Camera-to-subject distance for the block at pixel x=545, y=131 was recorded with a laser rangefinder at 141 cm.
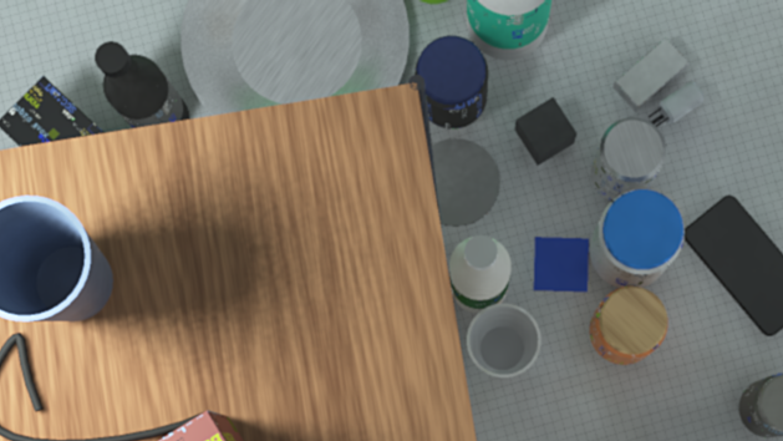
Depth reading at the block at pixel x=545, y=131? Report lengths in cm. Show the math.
Depth = 141.0 cm (your figure)
There's nothing to calculate: the depth is 141.0 cm.
